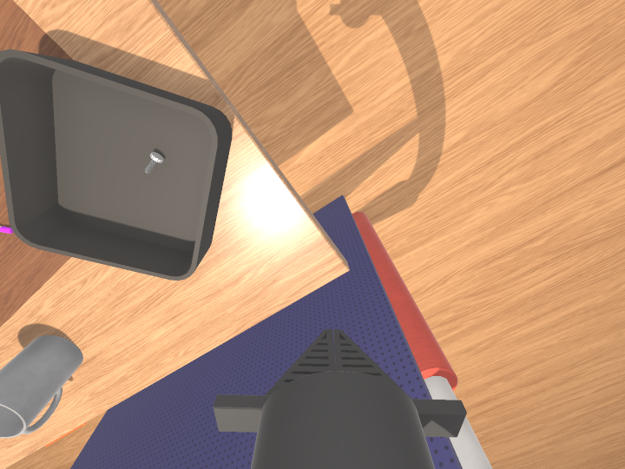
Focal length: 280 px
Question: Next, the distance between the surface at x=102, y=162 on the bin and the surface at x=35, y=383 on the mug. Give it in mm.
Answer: 333 millimeters

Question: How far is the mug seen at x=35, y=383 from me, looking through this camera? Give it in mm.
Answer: 402 millimeters

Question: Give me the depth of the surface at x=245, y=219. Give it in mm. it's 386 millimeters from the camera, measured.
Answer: 386 millimeters

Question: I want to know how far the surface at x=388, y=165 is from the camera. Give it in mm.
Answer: 1119 millimeters

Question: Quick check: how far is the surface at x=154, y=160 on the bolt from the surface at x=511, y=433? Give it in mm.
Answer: 2619 millimeters

